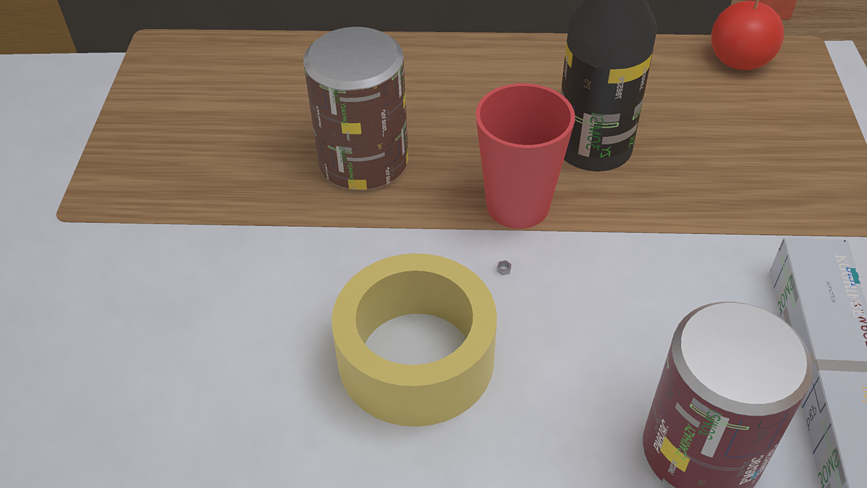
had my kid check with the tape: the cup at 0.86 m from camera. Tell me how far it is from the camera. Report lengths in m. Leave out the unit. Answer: 0.86
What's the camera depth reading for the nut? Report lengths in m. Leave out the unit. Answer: 0.907
